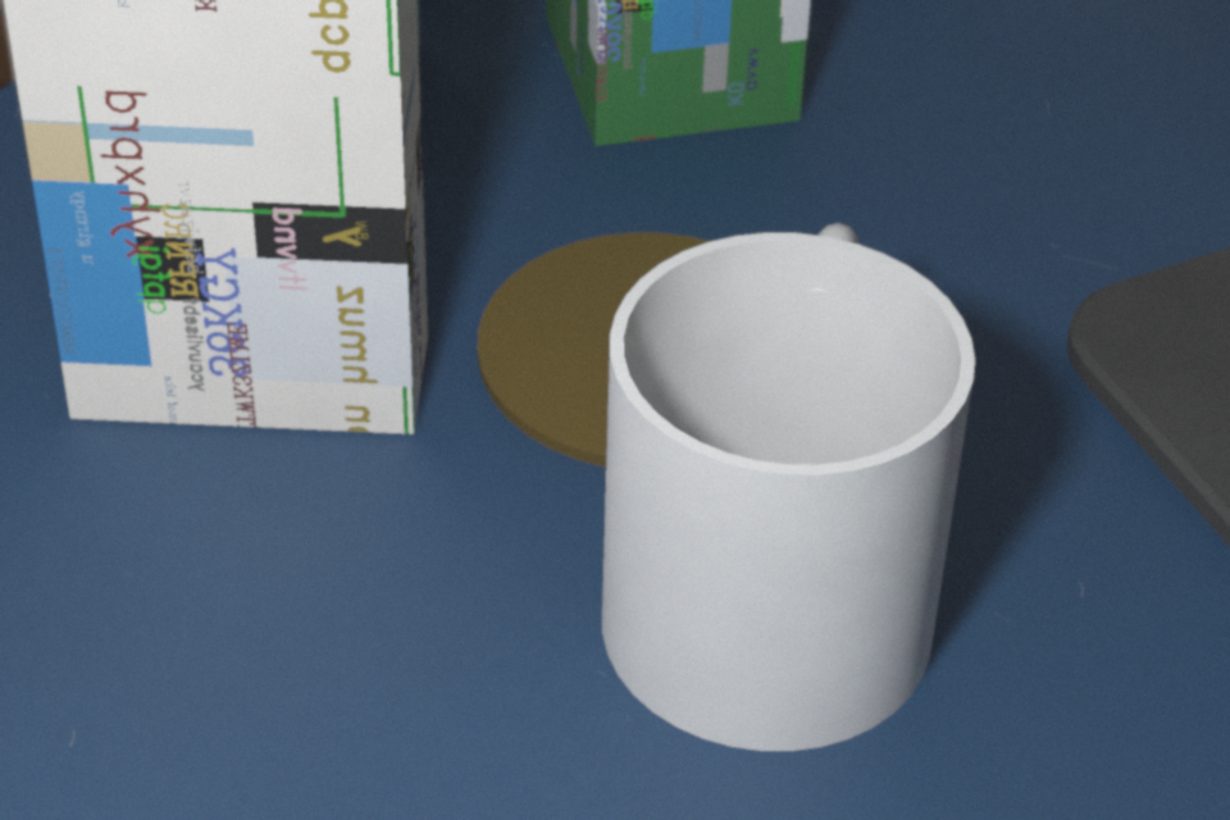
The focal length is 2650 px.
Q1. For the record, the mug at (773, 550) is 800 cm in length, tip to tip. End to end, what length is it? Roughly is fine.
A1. Roughly 12 cm. The 800 cm figure must have the wrong number or unit.

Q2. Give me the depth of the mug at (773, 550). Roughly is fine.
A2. I'd estimate 58 cm.

